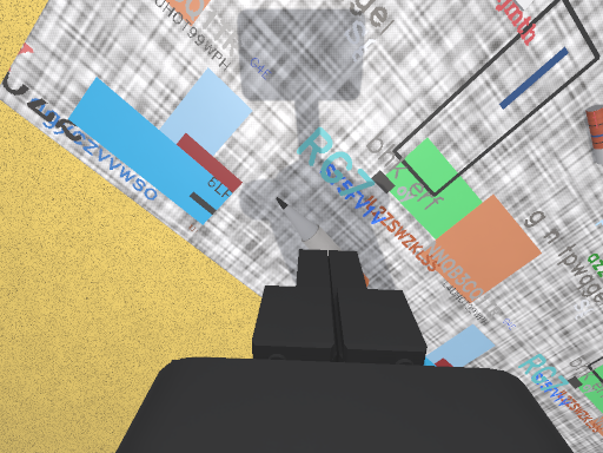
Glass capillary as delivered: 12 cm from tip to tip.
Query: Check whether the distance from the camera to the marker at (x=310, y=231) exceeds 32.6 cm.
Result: No.
